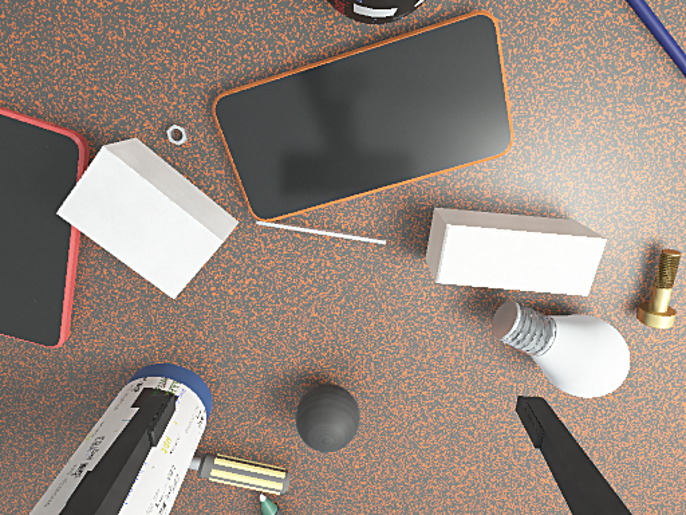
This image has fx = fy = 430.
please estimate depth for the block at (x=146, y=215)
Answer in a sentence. The camera is 219 mm from the block at (x=146, y=215).
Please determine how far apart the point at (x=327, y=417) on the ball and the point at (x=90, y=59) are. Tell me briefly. Roughly 240 mm in a straight line.
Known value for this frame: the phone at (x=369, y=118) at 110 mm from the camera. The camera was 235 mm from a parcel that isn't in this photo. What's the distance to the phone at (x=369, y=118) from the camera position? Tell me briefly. From what you told me, 110 mm.
